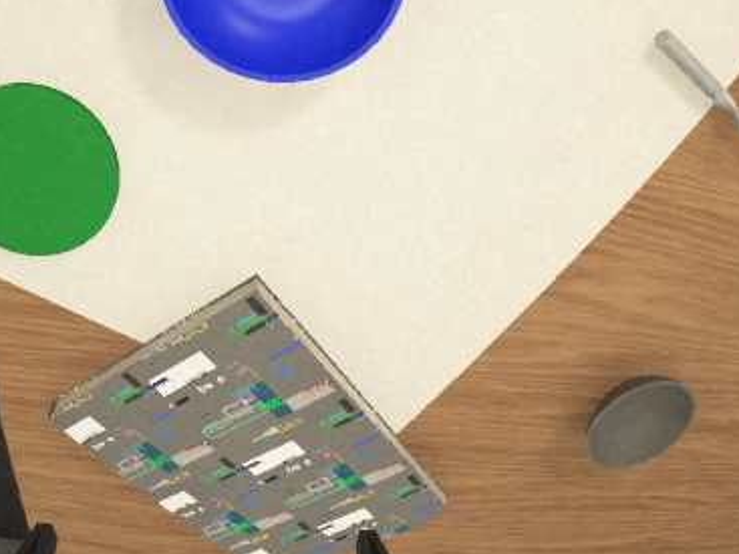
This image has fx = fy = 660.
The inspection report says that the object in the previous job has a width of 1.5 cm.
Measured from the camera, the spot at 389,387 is 39 cm away.
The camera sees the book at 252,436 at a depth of 38 cm.
